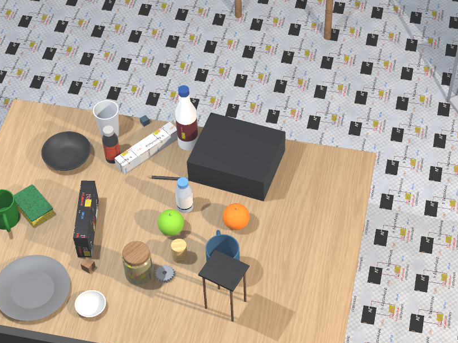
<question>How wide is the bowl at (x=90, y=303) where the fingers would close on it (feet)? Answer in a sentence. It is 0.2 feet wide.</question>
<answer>The bowl at (x=90, y=303) measures 0.2 feet across.</answer>
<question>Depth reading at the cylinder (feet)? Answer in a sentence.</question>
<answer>Seen from the camera, the cylinder lies at a depth of 7 feet.</answer>
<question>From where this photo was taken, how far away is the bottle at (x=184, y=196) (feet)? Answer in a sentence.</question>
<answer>In camera coordinates, the bottle at (x=184, y=196) has a depth of 7.2 feet.</answer>
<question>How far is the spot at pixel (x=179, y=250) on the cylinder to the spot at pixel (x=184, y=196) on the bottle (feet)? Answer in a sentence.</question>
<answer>The Euclidean distance from the spot at pixel (x=179, y=250) on the cylinder to the spot at pixel (x=184, y=196) on the bottle measures 0.4 feet.</answer>
